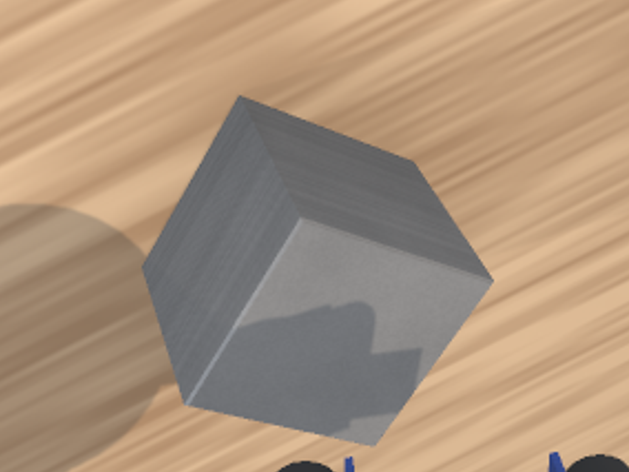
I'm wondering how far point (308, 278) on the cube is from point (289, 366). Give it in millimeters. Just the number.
20
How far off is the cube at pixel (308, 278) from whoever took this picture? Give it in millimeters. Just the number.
211
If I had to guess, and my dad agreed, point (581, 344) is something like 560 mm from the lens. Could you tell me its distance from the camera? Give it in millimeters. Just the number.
310
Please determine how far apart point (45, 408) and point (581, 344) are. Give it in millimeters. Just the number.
135
